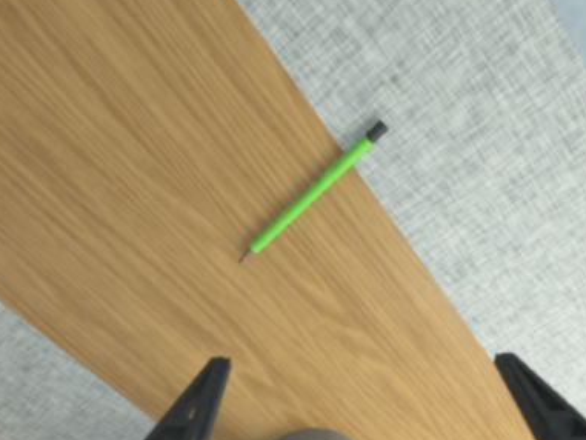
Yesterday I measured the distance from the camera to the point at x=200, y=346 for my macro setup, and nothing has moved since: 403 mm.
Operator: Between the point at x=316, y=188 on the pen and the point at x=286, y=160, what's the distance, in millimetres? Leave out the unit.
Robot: 32
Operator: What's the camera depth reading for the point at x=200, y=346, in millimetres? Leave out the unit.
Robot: 403
